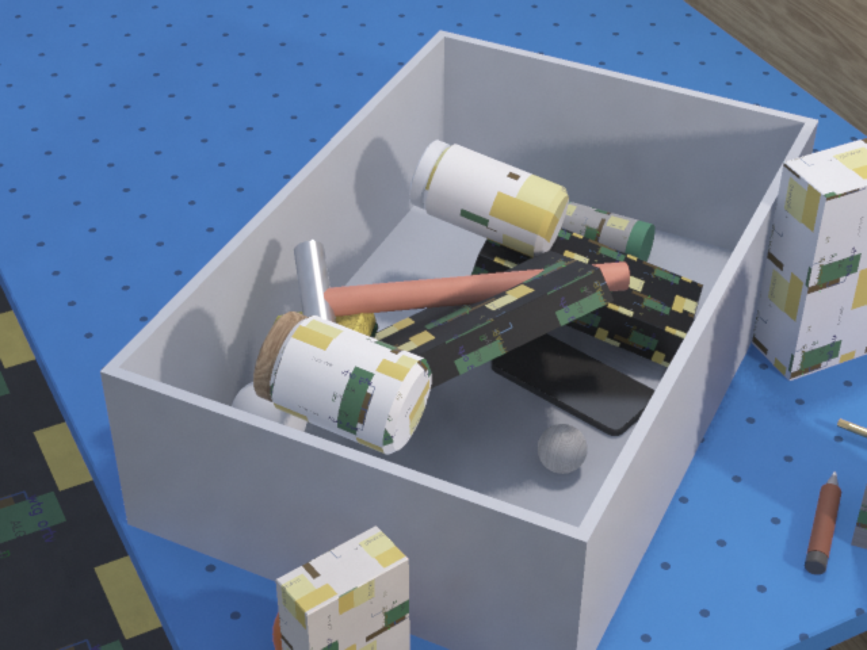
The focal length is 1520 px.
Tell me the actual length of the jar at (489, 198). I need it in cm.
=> About 14 cm
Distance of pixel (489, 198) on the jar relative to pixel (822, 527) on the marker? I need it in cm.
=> About 41 cm
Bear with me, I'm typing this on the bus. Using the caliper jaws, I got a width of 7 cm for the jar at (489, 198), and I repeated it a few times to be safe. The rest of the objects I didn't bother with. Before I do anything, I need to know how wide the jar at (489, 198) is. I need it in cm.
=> 7 cm
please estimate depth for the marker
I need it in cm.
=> About 128 cm
